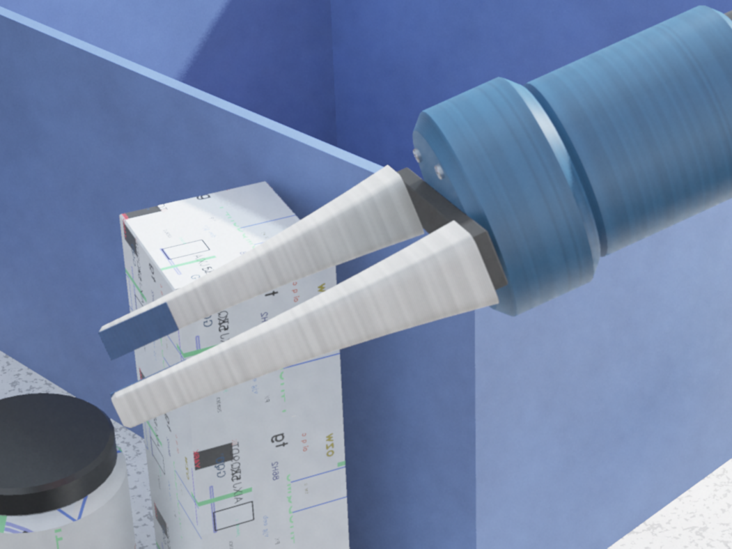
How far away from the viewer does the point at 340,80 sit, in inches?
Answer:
About 49.1 inches.
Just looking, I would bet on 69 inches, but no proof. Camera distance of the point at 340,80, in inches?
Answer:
About 49.1 inches.
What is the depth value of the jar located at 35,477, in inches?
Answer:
About 32.4 inches.
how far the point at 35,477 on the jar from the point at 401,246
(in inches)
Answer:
About 7.4 inches.
